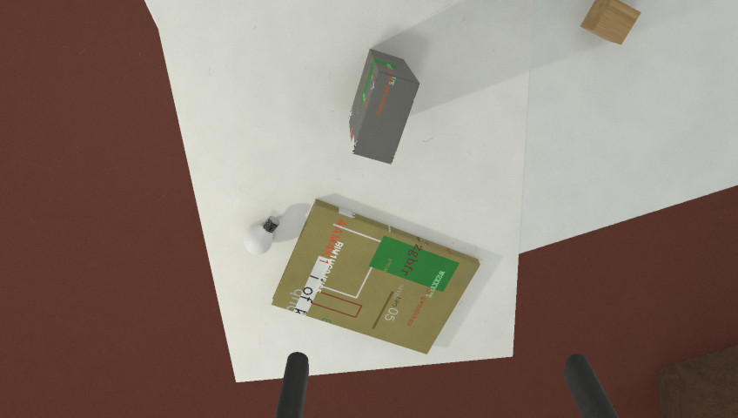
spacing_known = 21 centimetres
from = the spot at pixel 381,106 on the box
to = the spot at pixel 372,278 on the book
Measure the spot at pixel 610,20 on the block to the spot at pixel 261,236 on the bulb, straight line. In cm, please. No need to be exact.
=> 34 centimetres
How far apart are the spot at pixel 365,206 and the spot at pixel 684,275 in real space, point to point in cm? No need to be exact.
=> 135 centimetres
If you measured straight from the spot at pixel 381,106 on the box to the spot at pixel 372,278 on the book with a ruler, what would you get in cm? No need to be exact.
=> 21 centimetres
